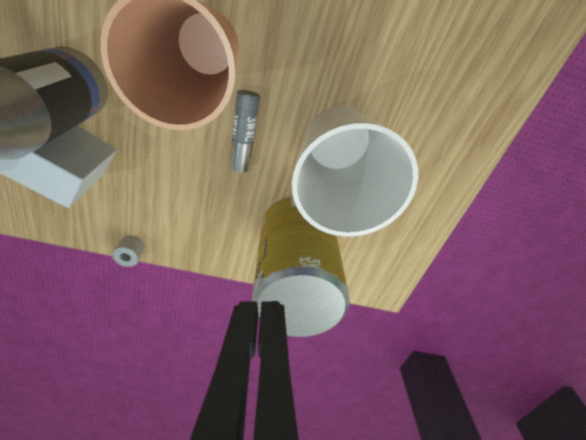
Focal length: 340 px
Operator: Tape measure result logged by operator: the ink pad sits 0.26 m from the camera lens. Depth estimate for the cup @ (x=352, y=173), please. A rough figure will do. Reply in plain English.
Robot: The z-distance from the camera to the cup @ (x=352, y=173) is 0.29 m.
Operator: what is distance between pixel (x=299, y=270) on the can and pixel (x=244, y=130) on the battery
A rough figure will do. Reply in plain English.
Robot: In the real scene, pixel (x=299, y=270) on the can and pixel (x=244, y=130) on the battery are separated by 0.12 m, point to point.
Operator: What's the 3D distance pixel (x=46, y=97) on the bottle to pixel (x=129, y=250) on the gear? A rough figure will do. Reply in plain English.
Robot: The straight-line distance between pixel (x=46, y=97) on the bottle and pixel (x=129, y=250) on the gear is 0.17 m.
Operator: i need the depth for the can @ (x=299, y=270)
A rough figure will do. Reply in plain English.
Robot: The range from the camera to the can @ (x=299, y=270) is 0.23 m.
